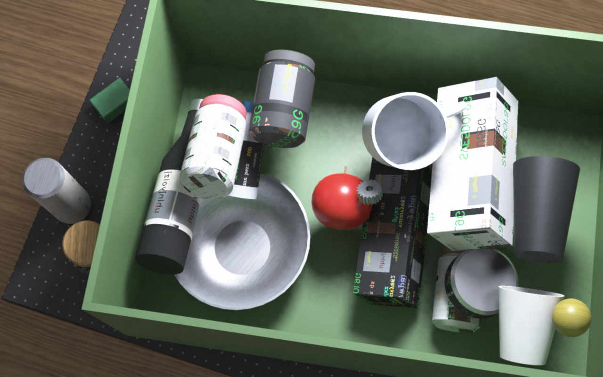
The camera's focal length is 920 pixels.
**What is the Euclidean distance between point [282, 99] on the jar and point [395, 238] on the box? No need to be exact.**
9 inches

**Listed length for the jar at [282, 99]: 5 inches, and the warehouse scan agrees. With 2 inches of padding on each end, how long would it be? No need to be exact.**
9 inches

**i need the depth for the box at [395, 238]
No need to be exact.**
48 inches

